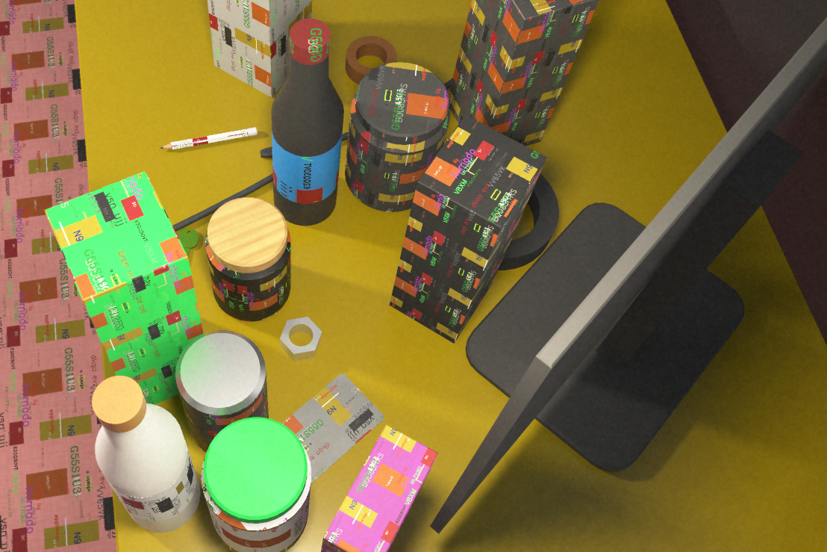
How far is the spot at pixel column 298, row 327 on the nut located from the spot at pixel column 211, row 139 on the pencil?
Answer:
21.8 cm
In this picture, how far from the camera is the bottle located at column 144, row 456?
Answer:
60.2 cm
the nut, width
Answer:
3.6 cm
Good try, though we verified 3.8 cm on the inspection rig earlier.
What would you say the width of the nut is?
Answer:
3.8 cm
